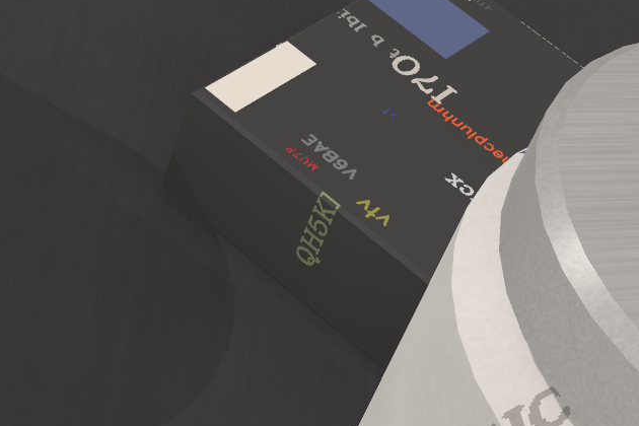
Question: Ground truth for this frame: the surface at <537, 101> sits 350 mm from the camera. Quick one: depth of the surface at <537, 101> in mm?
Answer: 350 mm

